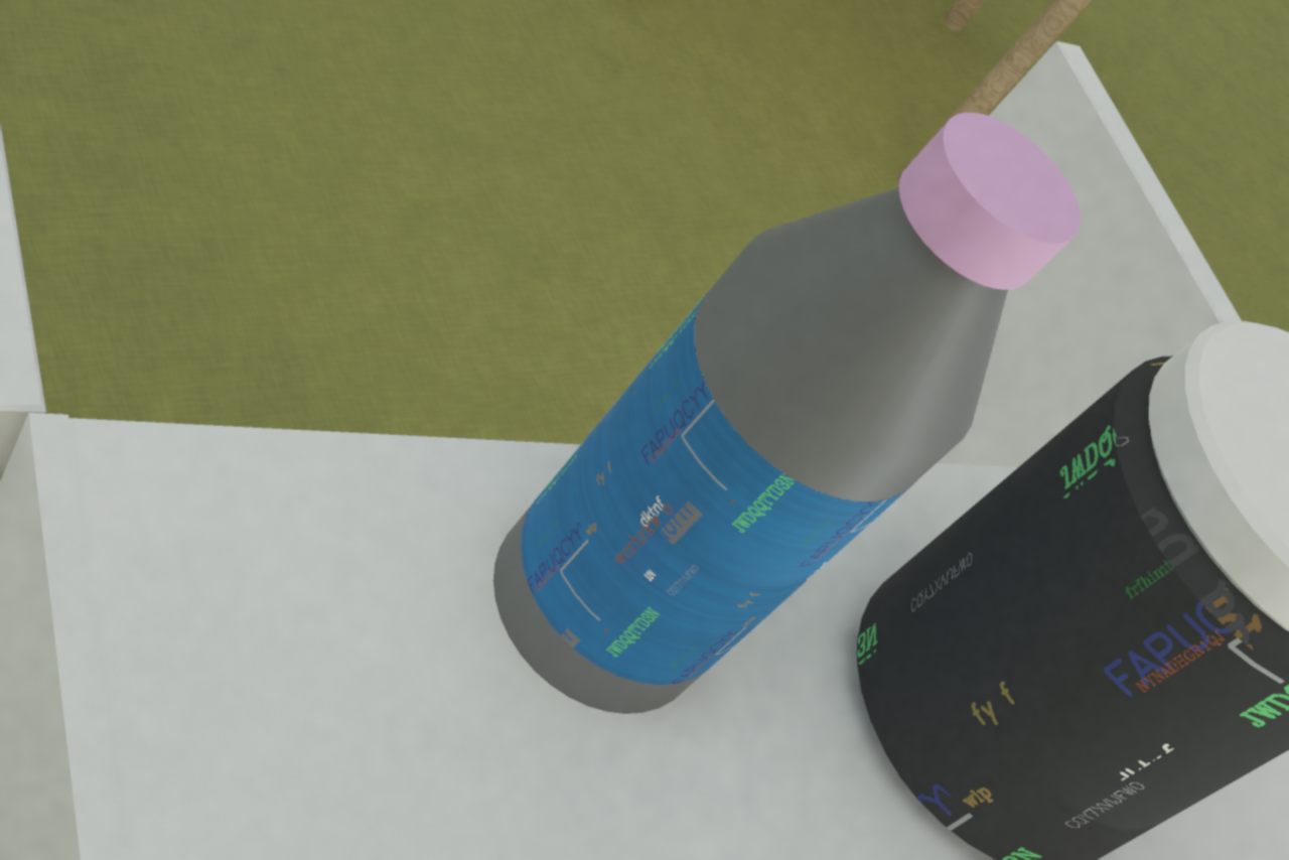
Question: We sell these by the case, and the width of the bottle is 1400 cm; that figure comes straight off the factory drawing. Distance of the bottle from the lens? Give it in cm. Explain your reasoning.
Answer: 1400 cm can't be right, so I'll go by the picture.
Real span: about 5.5 cm
Endpoints: (694, 307), (882, 512)
Span in pixels = sqrt((882 - 694)^2 + (512 - 307)^2) = 278 px
Focal length: about 1660 px
Depth = focal length * real span / span in pixels = 1660 * 5.5 / 278 = 32.8 cm
